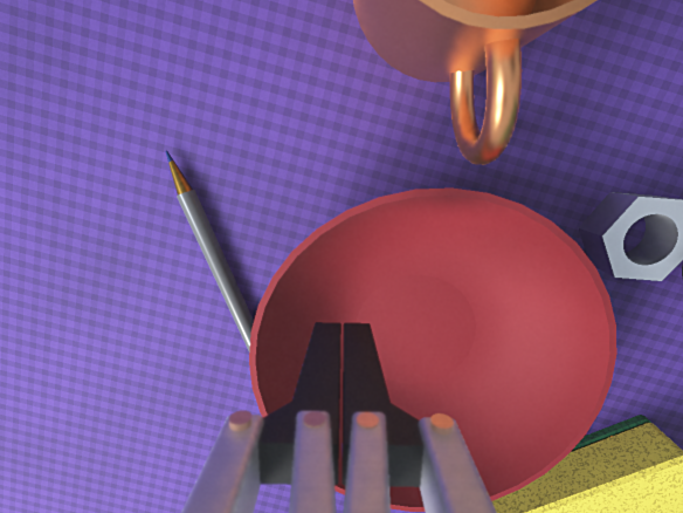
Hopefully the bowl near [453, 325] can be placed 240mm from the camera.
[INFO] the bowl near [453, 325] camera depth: 210mm.
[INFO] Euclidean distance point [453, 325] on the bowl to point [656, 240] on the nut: 107mm.
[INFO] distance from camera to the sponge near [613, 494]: 200mm.
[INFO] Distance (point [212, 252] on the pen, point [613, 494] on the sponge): 247mm.
